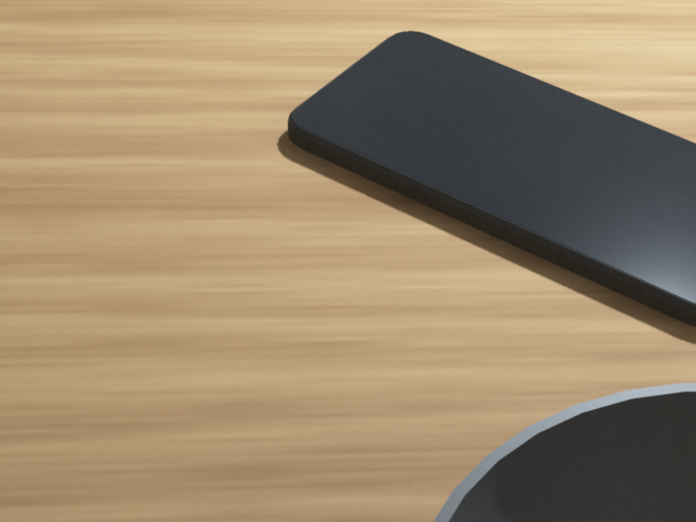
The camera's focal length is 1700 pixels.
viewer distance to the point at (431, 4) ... 0.629 meters
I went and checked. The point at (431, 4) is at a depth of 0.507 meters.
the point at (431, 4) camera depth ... 0.507 meters
